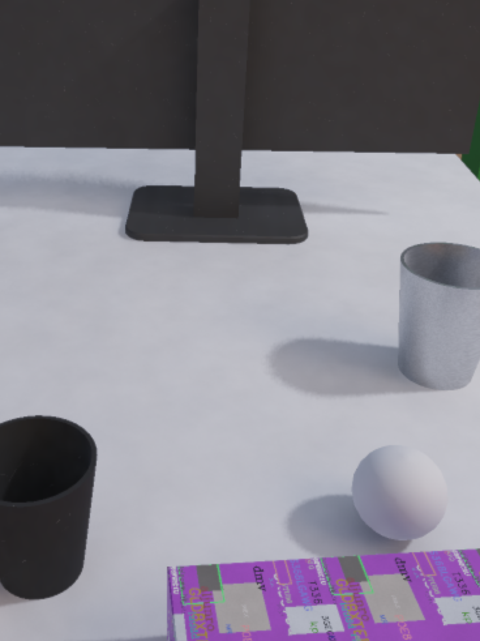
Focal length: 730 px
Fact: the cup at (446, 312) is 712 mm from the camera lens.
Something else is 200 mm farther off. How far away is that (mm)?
912
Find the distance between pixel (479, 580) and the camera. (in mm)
479
